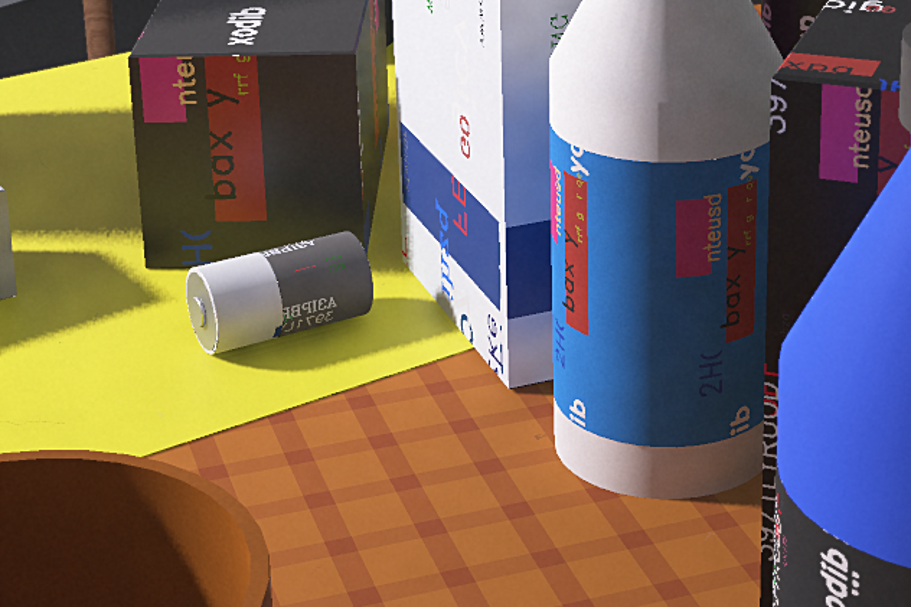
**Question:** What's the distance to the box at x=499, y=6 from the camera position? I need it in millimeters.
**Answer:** 537 mm

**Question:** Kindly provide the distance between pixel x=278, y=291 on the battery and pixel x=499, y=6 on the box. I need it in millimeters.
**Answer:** 119 mm

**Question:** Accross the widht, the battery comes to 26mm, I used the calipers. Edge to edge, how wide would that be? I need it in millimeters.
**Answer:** 26 mm

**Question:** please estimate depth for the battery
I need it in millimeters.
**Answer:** 604 mm

